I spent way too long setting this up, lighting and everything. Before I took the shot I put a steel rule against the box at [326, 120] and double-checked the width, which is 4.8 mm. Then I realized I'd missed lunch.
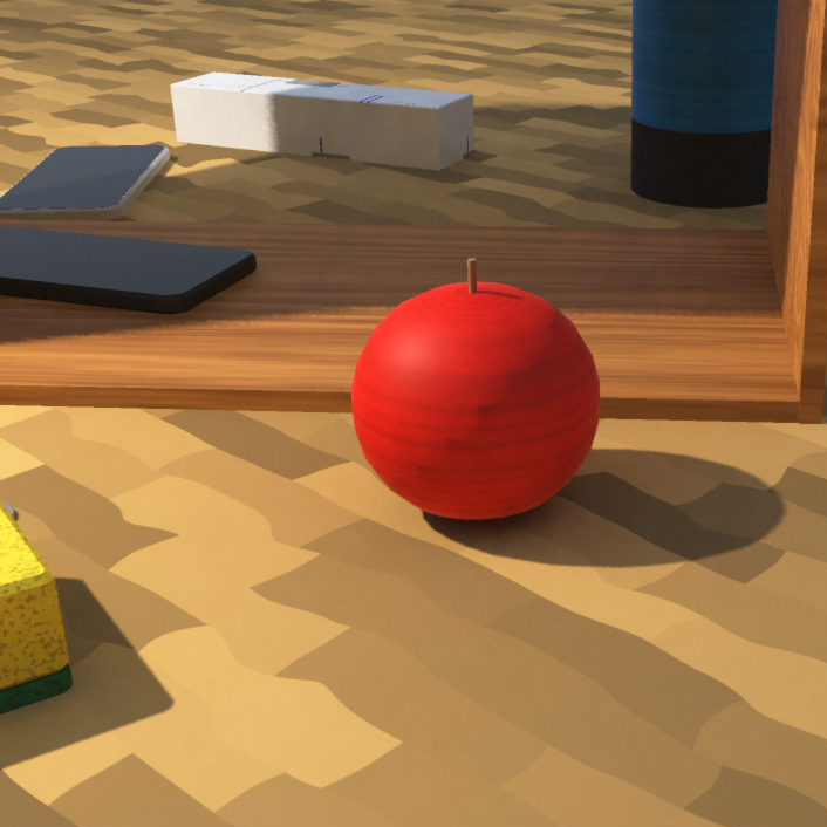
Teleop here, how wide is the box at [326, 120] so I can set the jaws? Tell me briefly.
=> It looks closer to 4.8 cm, so I'd double-check that 4.8 mm.
